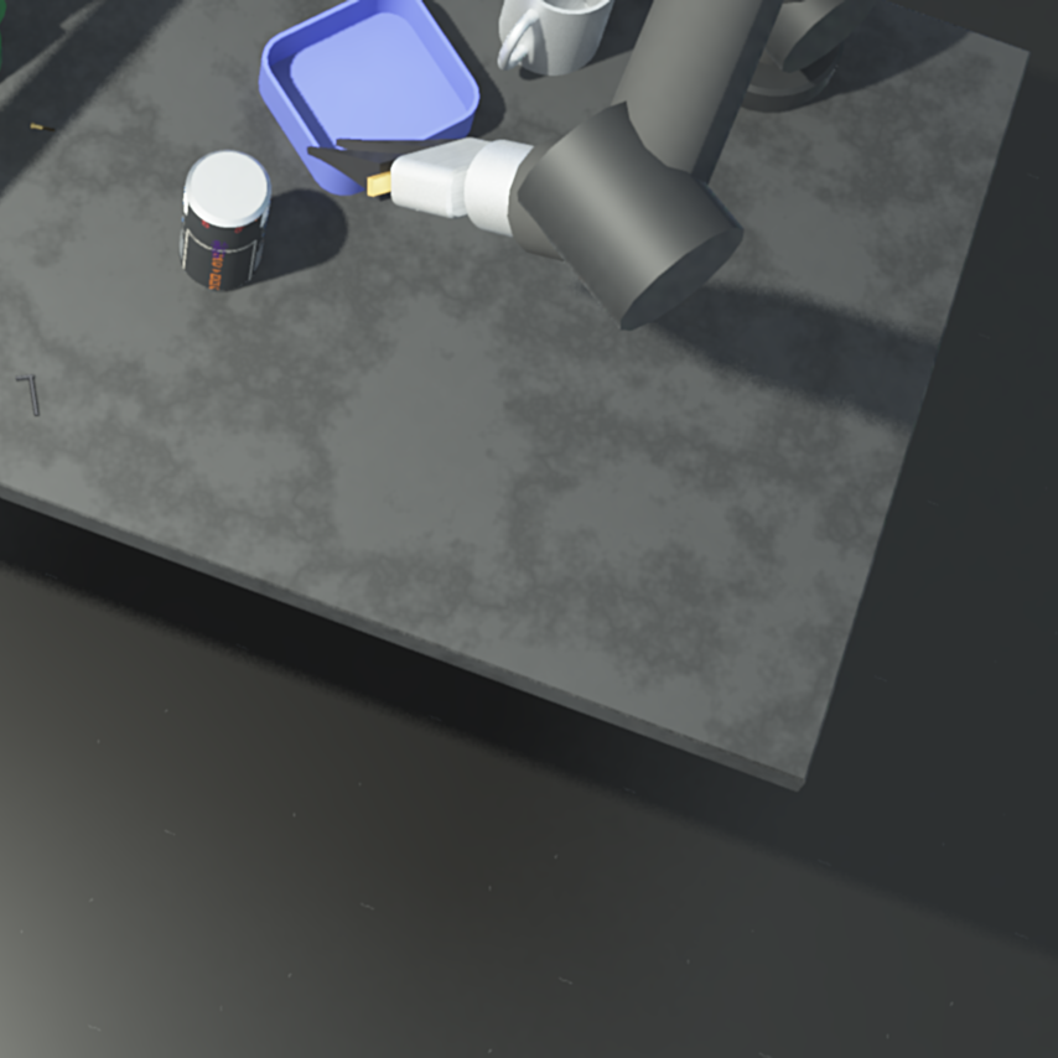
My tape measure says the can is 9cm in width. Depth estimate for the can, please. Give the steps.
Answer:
Actual span = 9.0 cm, as given
Edge pixels: (184, 214), (265, 226)
Span in pixels = √((265 - 184)² + (226 - 214)²) = 82 px
Focal length ≈ 2990 px
Distance from the camera = focal length · actual span / span in pixels = 2990 · 9.0 / 82 = 328.2 cm
